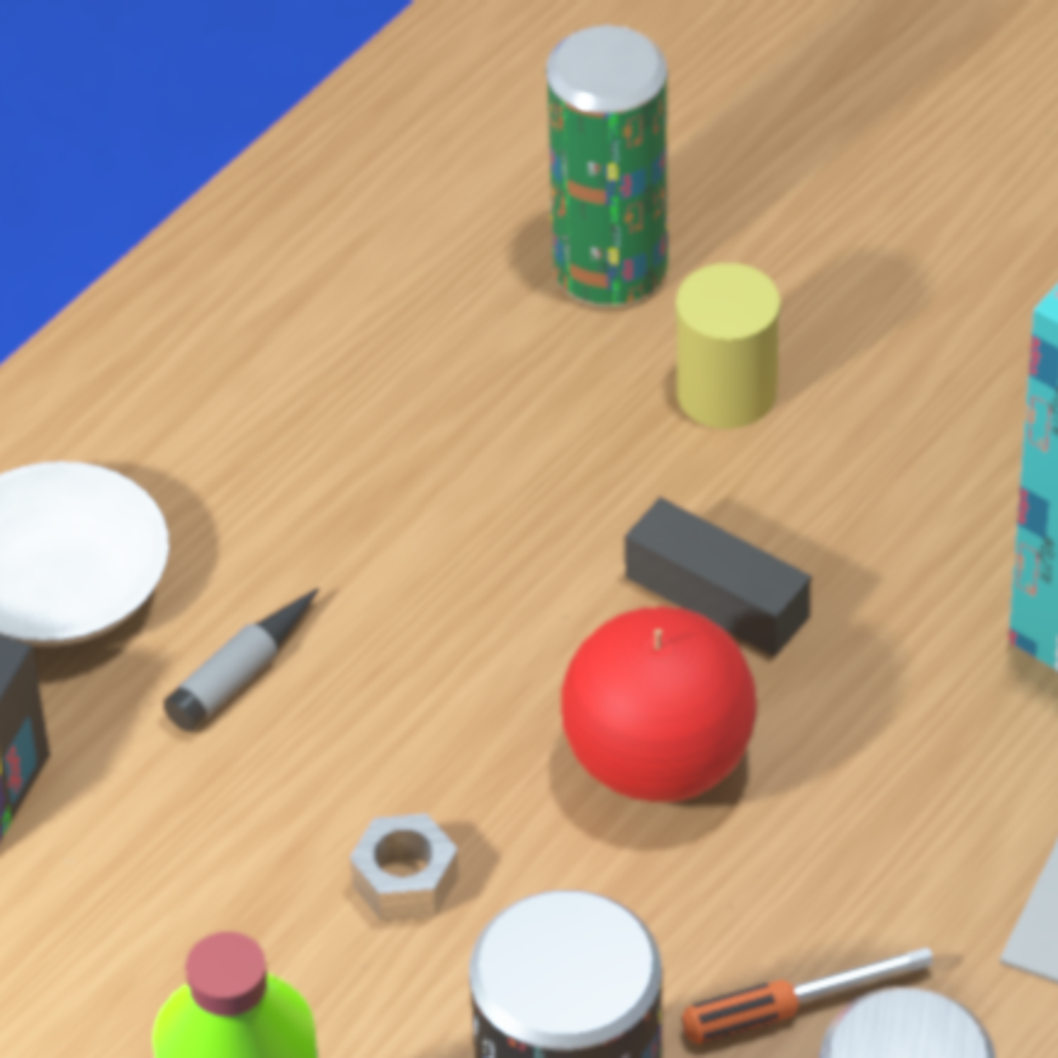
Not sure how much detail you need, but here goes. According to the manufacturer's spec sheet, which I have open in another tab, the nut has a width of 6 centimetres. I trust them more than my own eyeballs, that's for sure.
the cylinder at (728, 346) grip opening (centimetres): 6
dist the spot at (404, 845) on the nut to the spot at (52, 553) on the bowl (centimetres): 32
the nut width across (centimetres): 6
